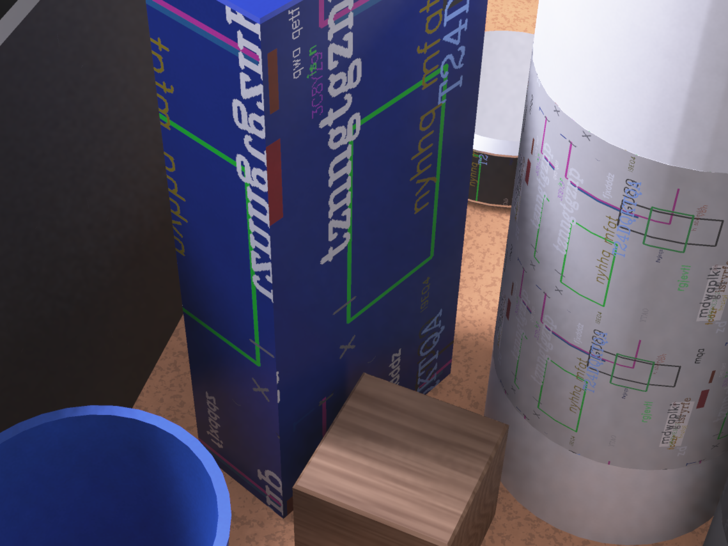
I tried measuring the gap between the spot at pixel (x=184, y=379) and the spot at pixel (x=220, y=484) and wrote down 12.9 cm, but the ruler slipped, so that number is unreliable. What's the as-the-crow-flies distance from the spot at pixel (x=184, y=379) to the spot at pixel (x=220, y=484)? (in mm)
150
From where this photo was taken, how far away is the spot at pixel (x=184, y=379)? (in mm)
449
